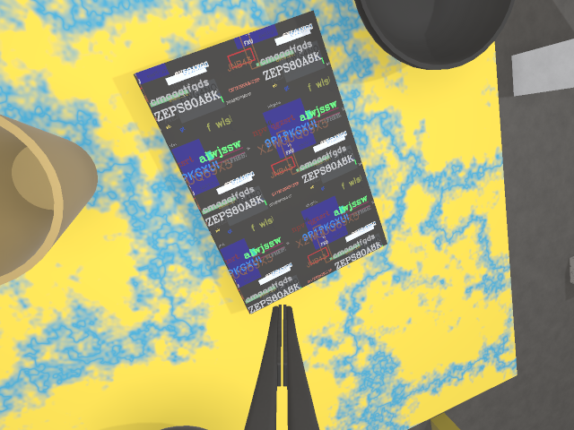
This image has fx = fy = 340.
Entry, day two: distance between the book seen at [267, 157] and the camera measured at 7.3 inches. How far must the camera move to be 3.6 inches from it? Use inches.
3.7 inches

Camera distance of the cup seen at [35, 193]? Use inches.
6.4 inches

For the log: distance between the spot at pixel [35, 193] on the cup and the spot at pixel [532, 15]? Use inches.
53.7 inches

